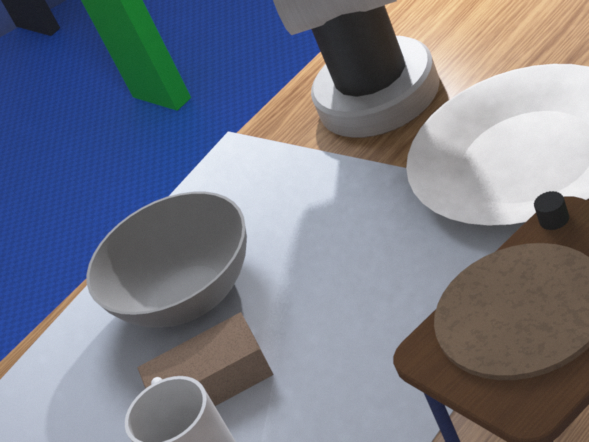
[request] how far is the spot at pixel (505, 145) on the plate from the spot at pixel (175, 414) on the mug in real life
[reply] 42.1 cm
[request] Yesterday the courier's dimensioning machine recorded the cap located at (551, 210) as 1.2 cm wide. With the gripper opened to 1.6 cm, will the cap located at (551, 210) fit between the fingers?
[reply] Yes
